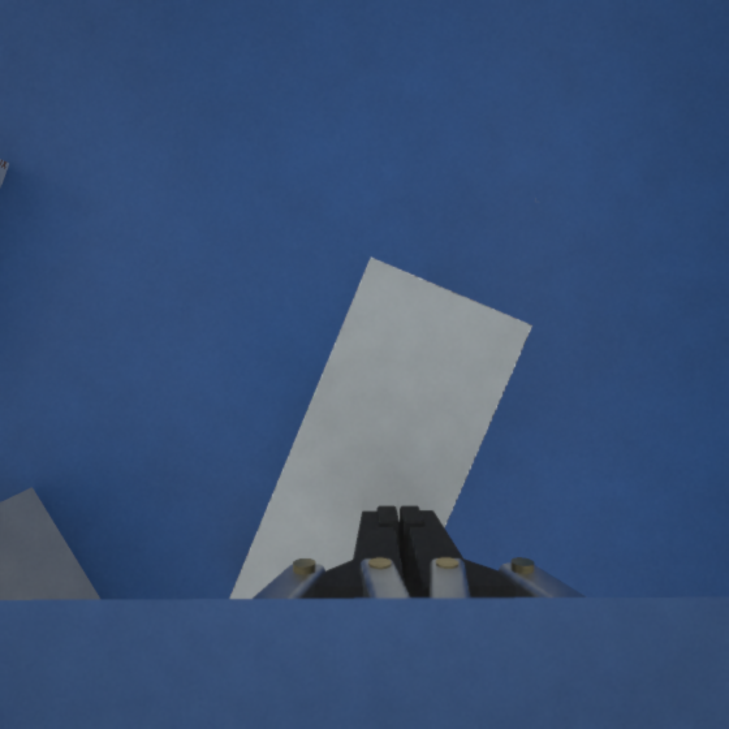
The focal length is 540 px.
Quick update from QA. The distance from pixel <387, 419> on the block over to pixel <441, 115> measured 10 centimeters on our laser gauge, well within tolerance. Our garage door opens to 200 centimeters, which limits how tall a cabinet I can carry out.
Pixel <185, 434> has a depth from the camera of 17.9 centimeters.
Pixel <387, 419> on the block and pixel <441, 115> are 10 centimeters apart.
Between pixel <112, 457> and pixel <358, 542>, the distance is 10.5 centimeters.
